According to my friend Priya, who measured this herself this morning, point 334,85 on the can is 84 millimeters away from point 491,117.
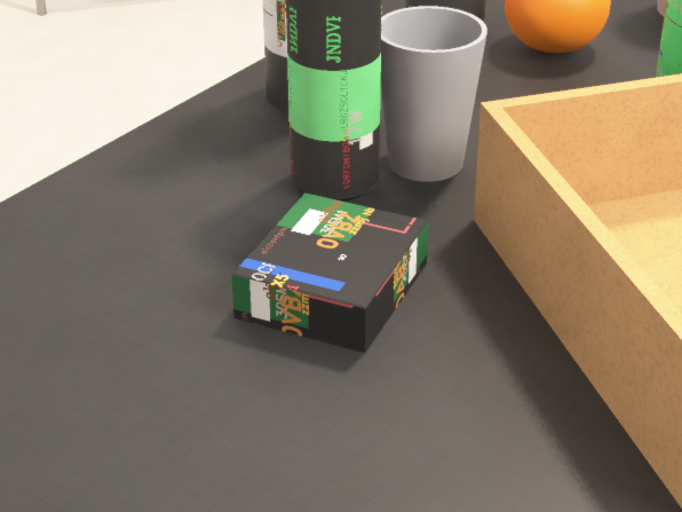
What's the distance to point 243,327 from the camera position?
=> About 630 millimeters
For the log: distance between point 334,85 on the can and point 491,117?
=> 84 millimeters
